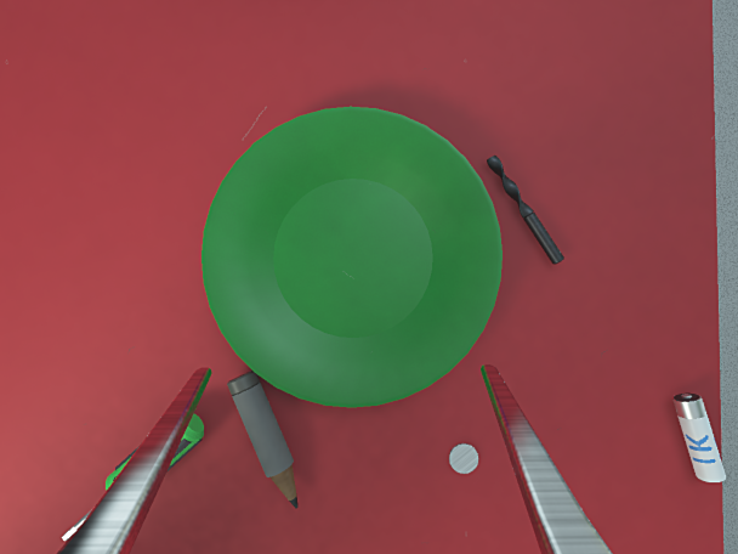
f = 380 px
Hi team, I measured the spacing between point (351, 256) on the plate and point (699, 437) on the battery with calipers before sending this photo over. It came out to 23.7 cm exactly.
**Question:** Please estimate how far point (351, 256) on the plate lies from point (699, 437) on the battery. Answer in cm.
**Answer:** 23.7 cm

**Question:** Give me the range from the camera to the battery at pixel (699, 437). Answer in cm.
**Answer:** 22.6 cm

